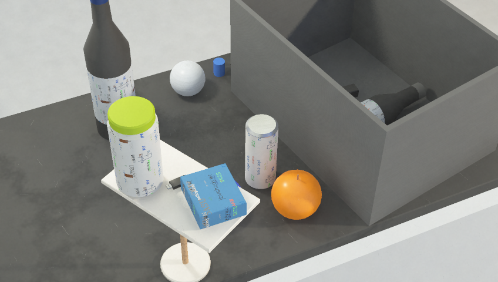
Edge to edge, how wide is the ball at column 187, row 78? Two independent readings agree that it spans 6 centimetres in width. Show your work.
Physical span ≈ 6.0 cm, as given
There's nothing to calculate: the width is 6.0 cm.
